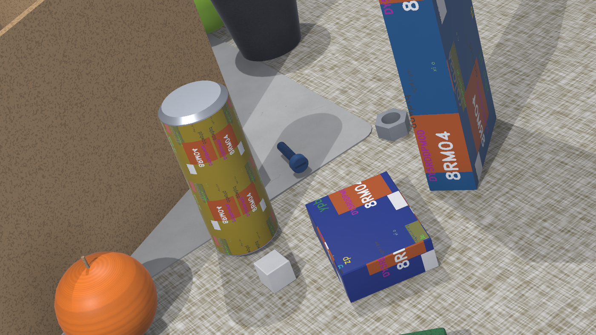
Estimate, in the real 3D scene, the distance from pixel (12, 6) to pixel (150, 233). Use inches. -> 11.4 inches
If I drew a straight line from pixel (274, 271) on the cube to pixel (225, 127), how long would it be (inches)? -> 4.3 inches
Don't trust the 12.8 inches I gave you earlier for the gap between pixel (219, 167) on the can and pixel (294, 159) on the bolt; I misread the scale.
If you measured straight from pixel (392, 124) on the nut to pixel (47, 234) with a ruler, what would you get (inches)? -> 11.6 inches
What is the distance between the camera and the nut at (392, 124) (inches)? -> 34.9 inches
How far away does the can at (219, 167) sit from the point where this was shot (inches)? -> 30.3 inches
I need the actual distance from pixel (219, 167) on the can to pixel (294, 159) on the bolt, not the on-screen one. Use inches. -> 4.9 inches
